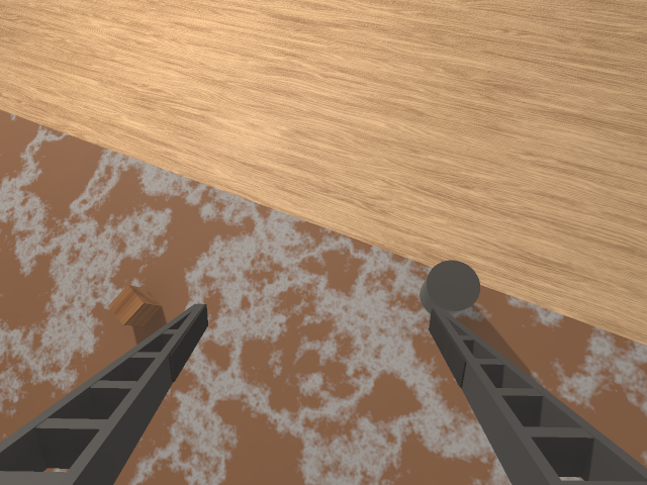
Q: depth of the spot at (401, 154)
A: 49.6 in.
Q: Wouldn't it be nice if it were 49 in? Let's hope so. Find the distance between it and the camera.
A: 49.6 in.
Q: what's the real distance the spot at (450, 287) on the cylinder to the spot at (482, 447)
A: 5.7 in.
